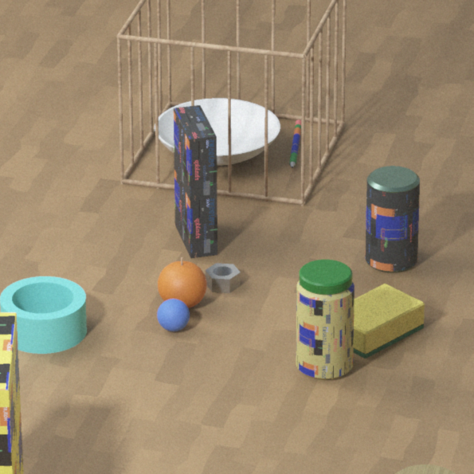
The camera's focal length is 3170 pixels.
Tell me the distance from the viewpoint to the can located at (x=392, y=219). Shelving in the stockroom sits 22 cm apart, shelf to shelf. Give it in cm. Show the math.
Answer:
Real size ~ 6.5 cm
Edges: (366, 218), (418, 219)
Size in pixels = sqrt((418 - 366)**2 + (219 - 218)**2) = 52 px
Distance = focal length * real size / size in pixels = 3170 * 6.5 / 52 = 396.2 cm
